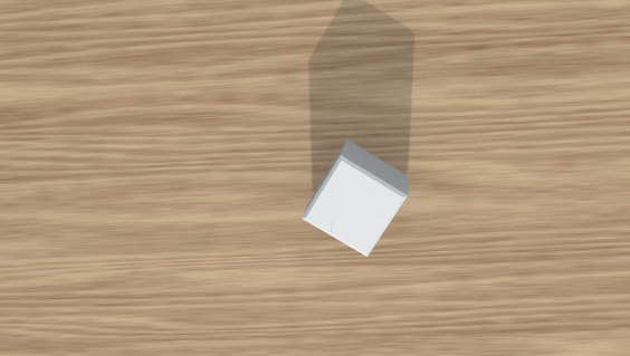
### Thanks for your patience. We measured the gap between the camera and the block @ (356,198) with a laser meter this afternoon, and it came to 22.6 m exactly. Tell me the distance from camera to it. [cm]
Roughly 22.6 cm. The 22.6 m figure must have the wrong number or unit.

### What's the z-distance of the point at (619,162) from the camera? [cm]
23.6 cm

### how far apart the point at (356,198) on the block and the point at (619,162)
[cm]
10.4 cm

